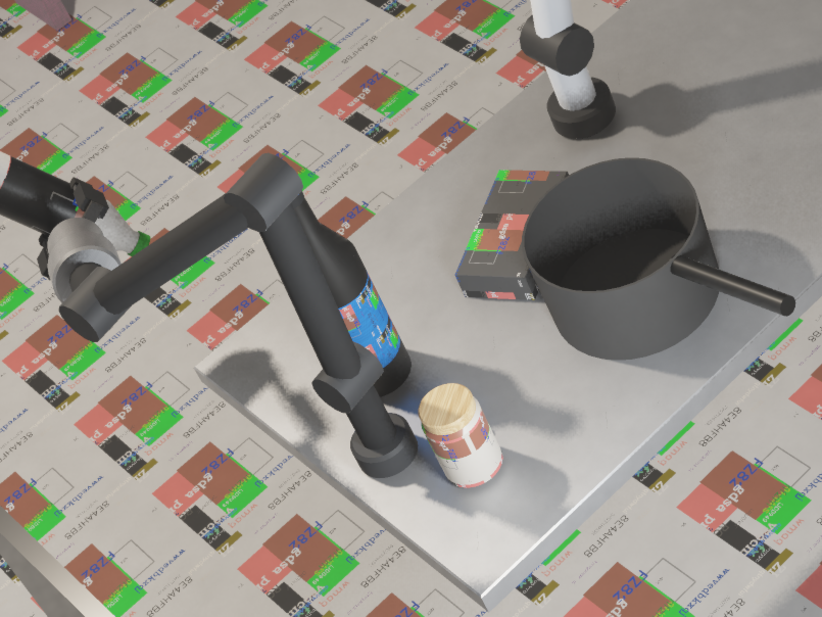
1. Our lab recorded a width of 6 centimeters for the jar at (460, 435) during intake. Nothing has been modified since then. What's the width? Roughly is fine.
6 centimeters
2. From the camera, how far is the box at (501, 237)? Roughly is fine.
about 248 centimeters
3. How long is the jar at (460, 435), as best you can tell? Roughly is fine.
about 11 centimeters
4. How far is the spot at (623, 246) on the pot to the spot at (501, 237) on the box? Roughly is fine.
about 13 centimeters
